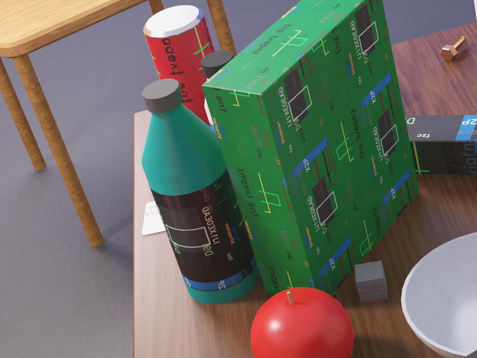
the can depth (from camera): 1093 mm
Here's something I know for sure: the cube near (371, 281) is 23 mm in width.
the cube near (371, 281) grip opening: 23 mm
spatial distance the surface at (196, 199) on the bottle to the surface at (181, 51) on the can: 289 mm
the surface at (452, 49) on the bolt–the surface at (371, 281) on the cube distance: 374 mm
